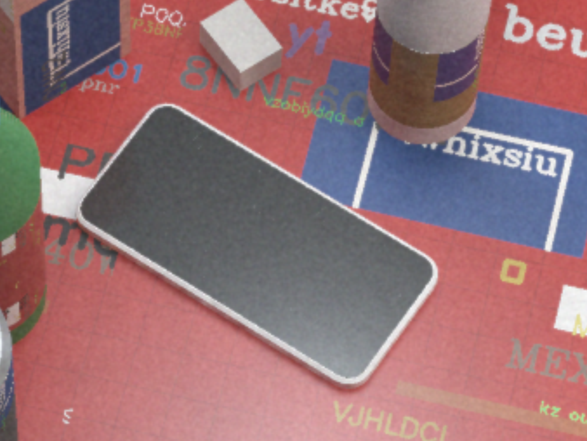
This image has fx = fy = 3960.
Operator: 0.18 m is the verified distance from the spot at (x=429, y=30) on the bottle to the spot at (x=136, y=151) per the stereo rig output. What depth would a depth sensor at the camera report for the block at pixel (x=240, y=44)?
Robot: Approximately 2.07 m.
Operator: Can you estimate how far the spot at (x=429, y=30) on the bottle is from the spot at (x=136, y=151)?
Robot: 0.18 m.
